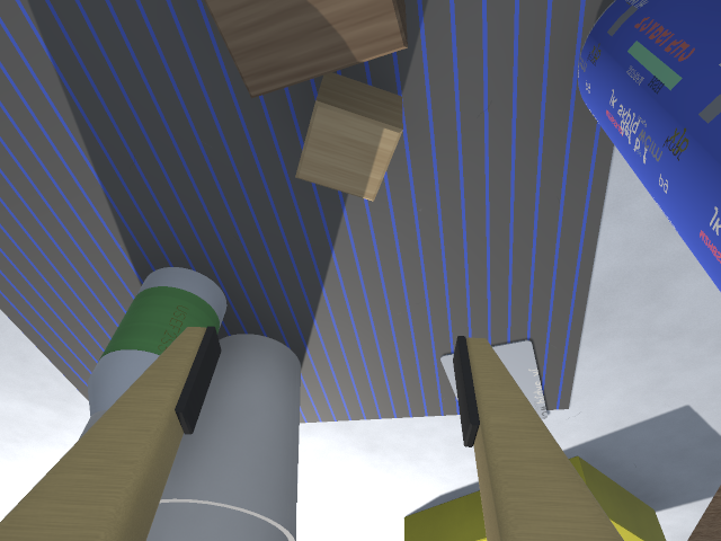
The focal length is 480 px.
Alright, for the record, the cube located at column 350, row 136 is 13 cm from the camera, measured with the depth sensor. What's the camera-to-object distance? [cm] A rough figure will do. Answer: 13 cm
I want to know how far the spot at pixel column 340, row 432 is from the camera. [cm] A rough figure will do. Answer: approx. 28 cm
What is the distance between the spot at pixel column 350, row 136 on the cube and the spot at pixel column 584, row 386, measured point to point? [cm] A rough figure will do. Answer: approx. 18 cm
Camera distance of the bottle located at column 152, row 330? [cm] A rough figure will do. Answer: approx. 17 cm
